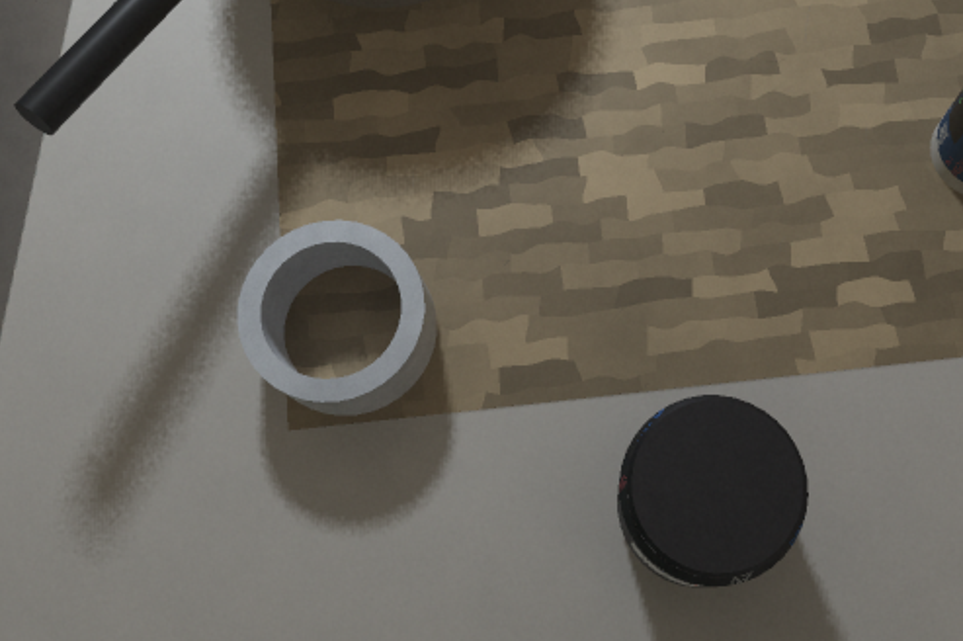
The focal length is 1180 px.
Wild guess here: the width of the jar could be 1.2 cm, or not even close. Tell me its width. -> Approximately 8.8 cm.
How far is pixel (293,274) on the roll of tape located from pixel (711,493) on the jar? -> Approximately 27.7 cm.
